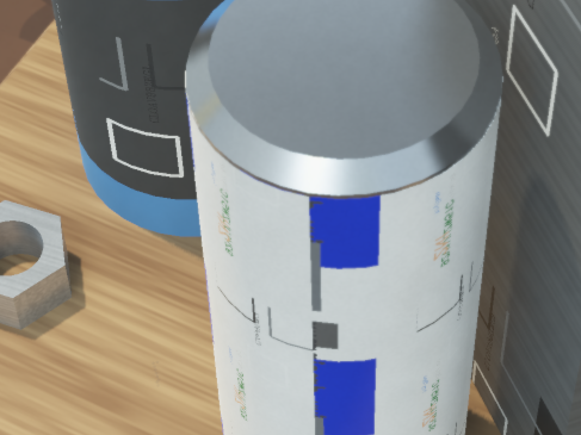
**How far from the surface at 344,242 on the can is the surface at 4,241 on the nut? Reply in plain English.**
The distance is about 16.2 centimetres.

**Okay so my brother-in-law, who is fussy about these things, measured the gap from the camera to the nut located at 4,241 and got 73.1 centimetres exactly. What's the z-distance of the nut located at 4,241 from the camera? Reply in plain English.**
73.1 centimetres, going by the figure you gave.

